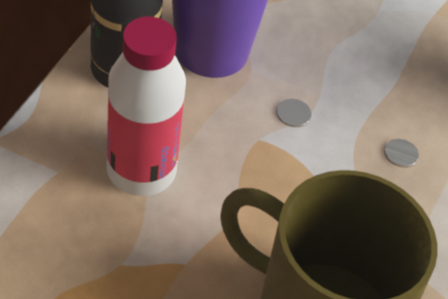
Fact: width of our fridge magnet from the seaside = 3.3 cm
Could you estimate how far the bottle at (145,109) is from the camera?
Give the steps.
True size ≈ 4.4 cm
Edges: (108, 103), (183, 108)
Size in pixels = sqrt((183 - 108)^2 + (108 - 103)^2) = 75 px
Focal length ≈ 1070 px
Depth = focal length * true size / size in pixels = 1070 * 4.4 / 75 = 62.8 cm
